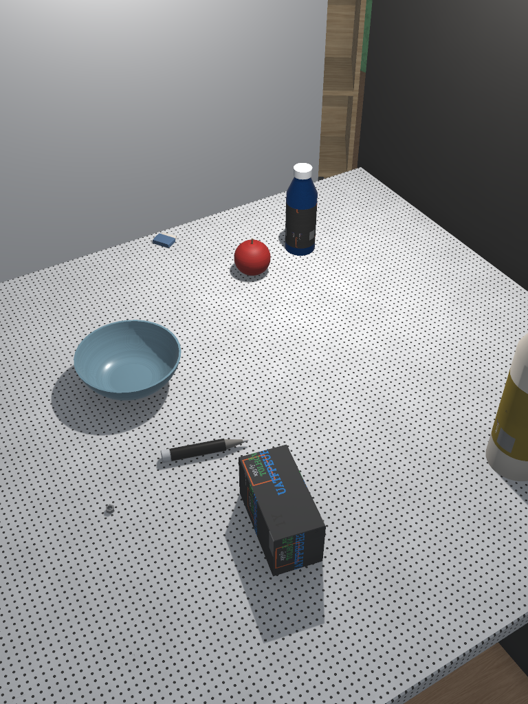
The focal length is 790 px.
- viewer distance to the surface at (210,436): 1.058 m
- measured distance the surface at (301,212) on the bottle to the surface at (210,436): 0.437 m
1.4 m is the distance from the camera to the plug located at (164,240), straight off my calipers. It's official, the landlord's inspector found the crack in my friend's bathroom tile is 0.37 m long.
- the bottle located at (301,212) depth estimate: 1.32 m
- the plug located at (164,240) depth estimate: 1.4 m
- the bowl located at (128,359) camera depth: 1.181 m
